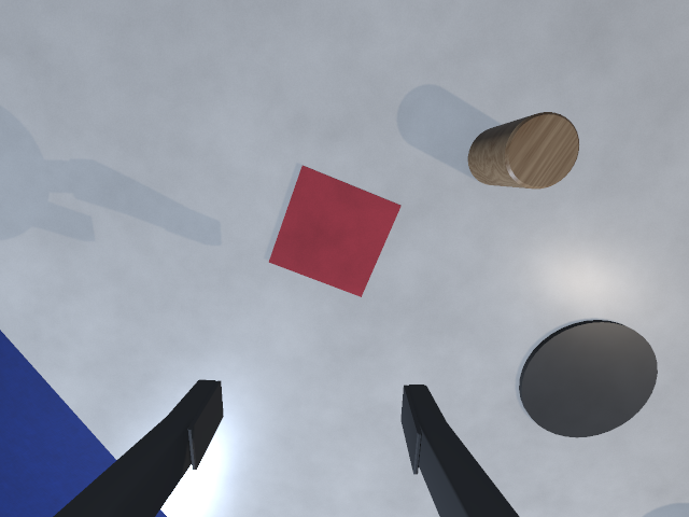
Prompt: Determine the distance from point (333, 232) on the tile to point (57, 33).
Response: 21 cm

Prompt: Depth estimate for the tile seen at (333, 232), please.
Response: 22.6 cm

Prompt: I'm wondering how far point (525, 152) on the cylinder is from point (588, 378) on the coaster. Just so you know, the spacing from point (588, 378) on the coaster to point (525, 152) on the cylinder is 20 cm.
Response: 20 cm

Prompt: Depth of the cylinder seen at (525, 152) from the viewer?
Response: 16.3 cm

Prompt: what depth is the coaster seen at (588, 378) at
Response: 25.4 cm

